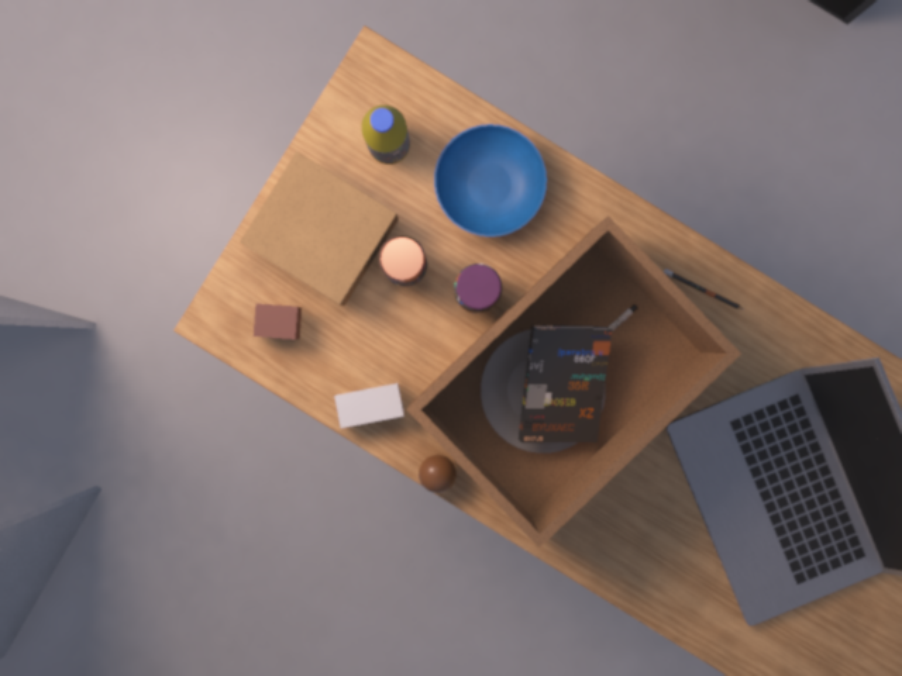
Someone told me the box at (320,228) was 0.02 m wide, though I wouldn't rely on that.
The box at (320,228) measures 0.18 m across.
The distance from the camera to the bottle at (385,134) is 1.59 m.
